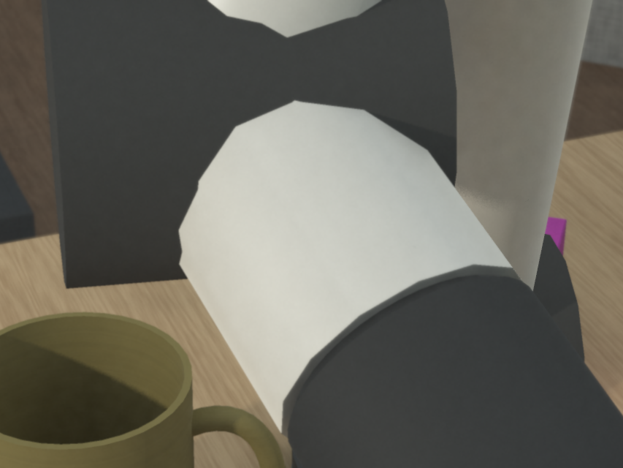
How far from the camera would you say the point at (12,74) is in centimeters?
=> about 331.4 cm
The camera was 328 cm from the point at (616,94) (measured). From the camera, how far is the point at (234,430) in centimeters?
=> about 68.2 cm
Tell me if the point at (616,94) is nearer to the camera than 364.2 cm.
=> yes
